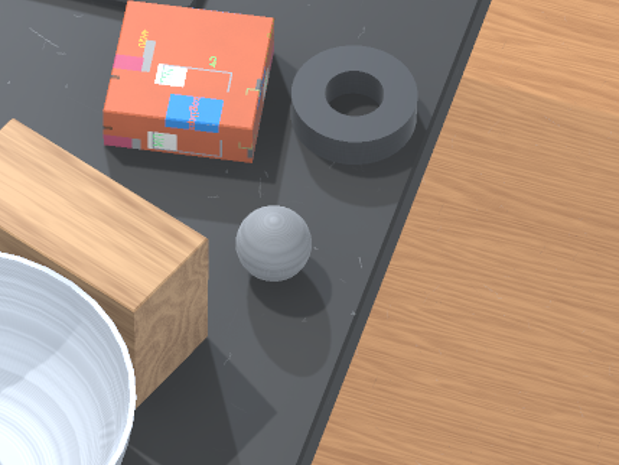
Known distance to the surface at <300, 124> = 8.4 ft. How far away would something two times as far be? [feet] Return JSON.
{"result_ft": 16.8}
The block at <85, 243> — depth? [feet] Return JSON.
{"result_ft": 7.9}
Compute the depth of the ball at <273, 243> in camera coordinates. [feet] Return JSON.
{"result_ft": 8.1}
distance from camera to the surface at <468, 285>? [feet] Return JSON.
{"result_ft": 11.5}
